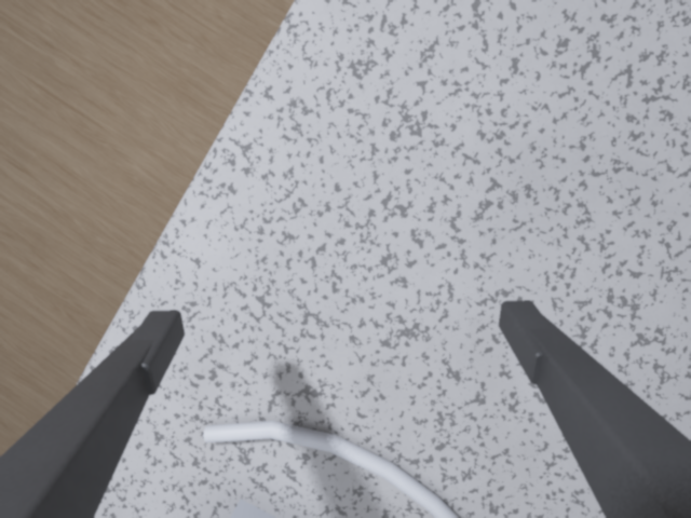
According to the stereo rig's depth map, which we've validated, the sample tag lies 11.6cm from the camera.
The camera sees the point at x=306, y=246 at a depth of 17.6cm.
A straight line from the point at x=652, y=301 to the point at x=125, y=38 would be 105.4cm long.
